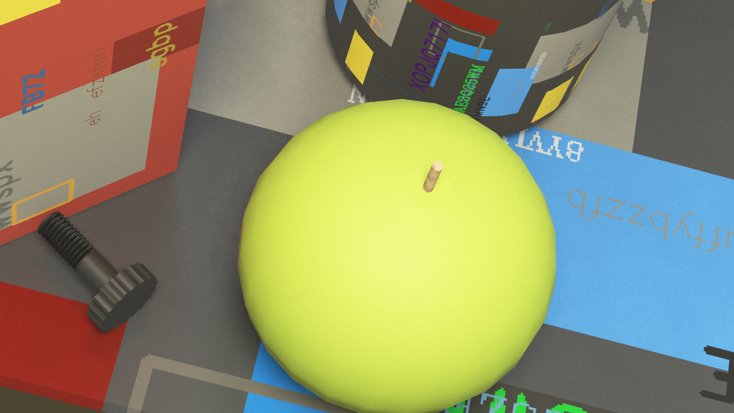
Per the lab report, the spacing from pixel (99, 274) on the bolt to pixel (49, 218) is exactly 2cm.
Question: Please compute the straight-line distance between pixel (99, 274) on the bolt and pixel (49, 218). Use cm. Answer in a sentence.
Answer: As the crow flies, pixel (99, 274) on the bolt to pixel (49, 218) is 2 centimeters.

